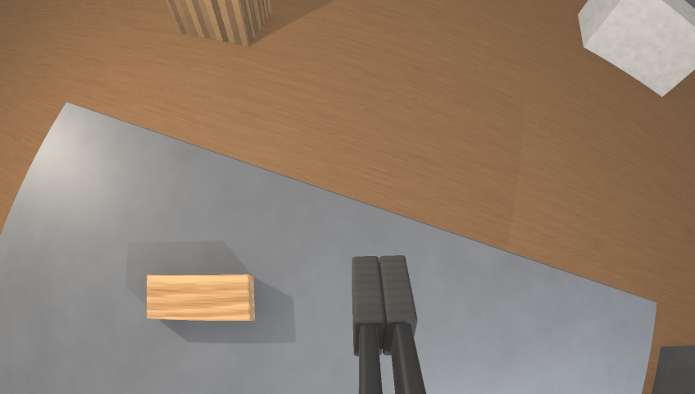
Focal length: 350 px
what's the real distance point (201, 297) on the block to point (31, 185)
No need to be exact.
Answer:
33 centimeters
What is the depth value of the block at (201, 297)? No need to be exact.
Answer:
30 centimeters
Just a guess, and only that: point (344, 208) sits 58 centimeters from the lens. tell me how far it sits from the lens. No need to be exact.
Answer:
37 centimeters
